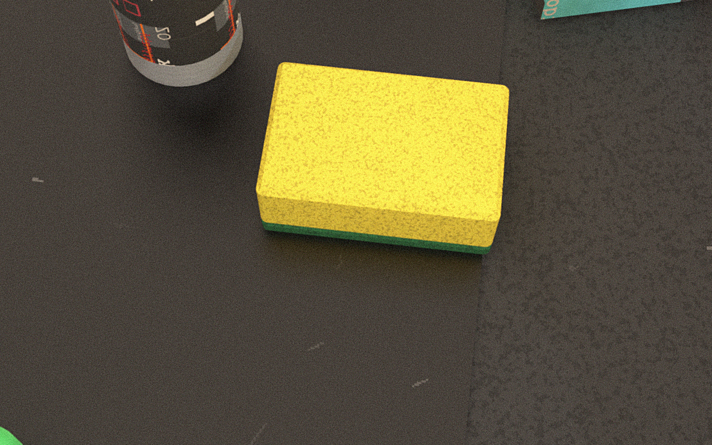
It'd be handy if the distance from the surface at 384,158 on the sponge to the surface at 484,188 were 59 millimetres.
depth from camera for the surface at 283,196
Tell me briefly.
Measured from the camera, the surface at 283,196 is 376 millimetres away.
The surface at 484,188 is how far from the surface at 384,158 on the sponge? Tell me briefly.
Straight-line distance, the surface at 384,158 on the sponge to the surface at 484,188: 37 millimetres.
